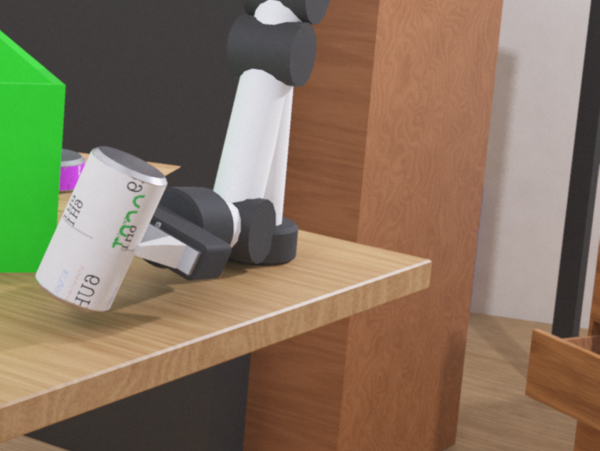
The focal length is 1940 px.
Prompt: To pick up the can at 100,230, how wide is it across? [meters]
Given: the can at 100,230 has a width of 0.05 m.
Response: 0.05 m

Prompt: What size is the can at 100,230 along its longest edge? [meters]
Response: 0.1 m

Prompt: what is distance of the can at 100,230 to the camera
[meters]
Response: 1.21 m

